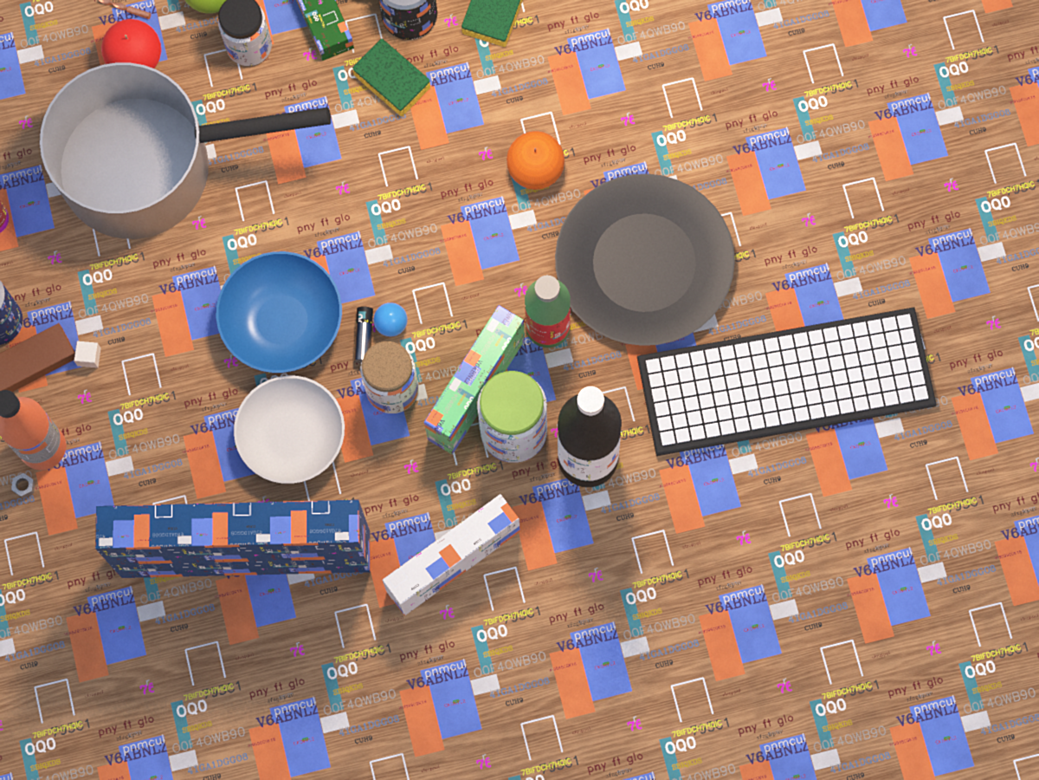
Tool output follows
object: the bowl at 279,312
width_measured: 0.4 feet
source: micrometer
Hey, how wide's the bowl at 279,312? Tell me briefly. Width-wise, the bowl at 279,312 comes in at 0.4 feet.
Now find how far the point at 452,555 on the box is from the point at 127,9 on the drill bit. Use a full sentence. The distance from the point at 127,9 on the drill bit to the point at 452,555 on the box is 2.2 feet.
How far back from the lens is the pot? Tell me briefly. Measured from the camera, the pot is 8.6 feet away.
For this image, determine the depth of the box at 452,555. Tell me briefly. The box at 452,555 is at a depth of 8 feet.
